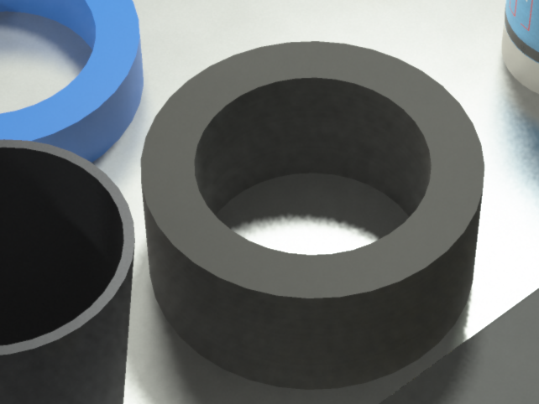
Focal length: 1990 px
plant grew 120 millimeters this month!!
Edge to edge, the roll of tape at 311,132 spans 106 millimeters.
